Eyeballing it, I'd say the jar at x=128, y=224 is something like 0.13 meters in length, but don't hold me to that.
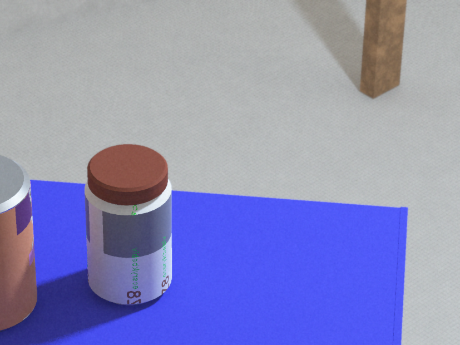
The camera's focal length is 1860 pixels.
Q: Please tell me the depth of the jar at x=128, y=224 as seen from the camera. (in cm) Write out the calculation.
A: Actual span: about 11.4 cm
Opposite edges: (126, 144), (130, 304)
Span in pixels = sqrt((130 - 126)^2 + (304 - 144)^2) = 160 px
Depth = focal length * actual span / span in pixels = 1860 * 11.4 / 160 = 132.5 cm
